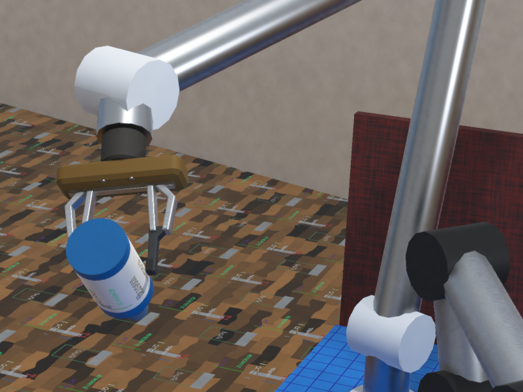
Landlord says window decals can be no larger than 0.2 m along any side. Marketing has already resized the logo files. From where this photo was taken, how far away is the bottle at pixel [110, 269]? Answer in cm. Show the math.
Real size ≈ 6.6 cm
Edges: (86, 287), (137, 254)
Apparent size = sqrt((137 - 86)^2 + (287 - 254)^2) = 61 px
Focal length ≈ 1430 px
Depth = focal length * real size / apparent size = 1430 * 6.6 / 61 = 154.7 cm
